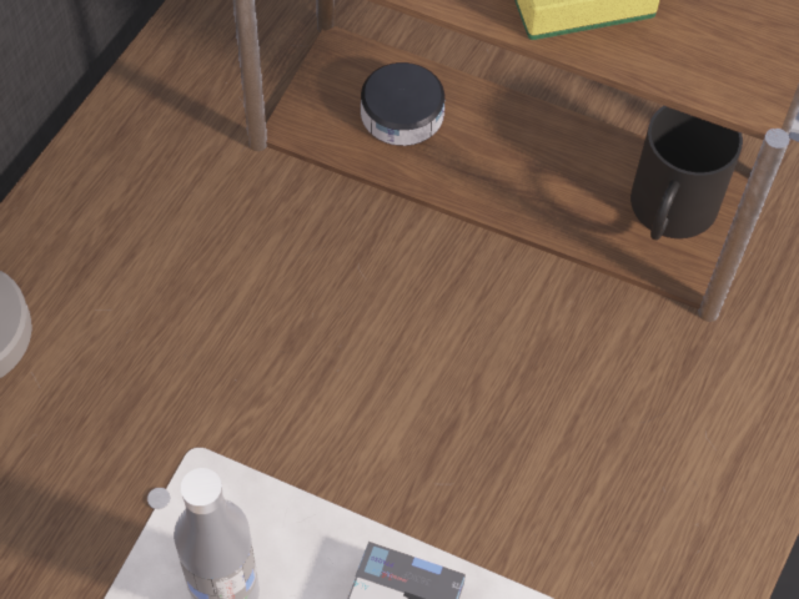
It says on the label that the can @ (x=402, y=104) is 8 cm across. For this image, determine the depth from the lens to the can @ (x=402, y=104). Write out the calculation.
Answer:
Actual size = 8.0 cm (from the question)
Edge pixels: (361, 104), (443, 104)
Size in the image = 443 - 361 = 82 px
Focal length ~ 1570 px
Depth = focal length * actual size / size in the image = 1570 * 8.0 / 82 = 153.2 cm
